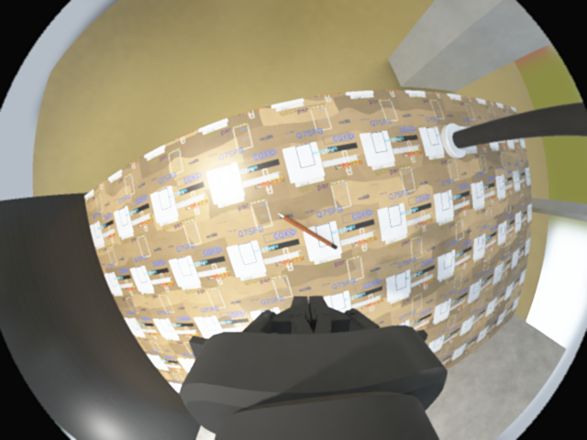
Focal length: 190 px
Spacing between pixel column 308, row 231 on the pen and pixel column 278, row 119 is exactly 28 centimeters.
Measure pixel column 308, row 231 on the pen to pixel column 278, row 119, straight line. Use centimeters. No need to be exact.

28 centimeters.

